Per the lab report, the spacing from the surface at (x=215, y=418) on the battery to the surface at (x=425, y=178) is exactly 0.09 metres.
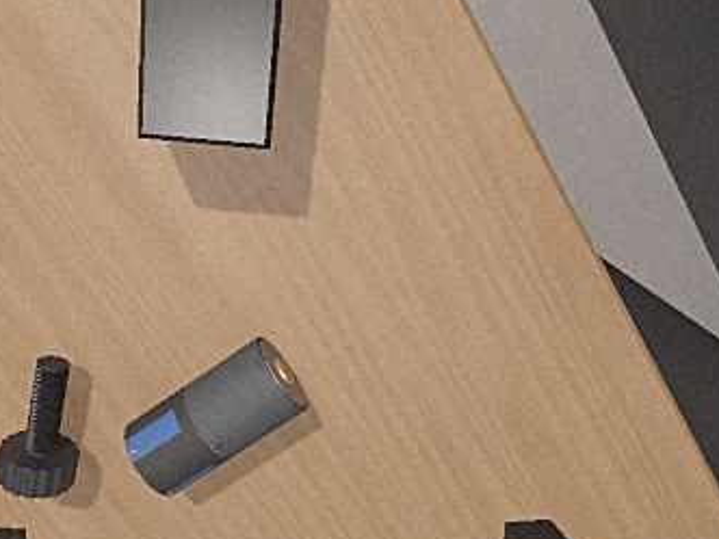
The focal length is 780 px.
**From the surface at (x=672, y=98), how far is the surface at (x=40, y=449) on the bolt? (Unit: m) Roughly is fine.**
0.99 metres

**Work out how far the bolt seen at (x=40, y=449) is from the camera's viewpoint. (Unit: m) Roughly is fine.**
0.22 metres

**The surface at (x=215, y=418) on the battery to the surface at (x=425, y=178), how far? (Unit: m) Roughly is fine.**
0.09 metres

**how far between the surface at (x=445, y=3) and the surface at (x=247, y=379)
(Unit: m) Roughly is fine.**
0.11 metres

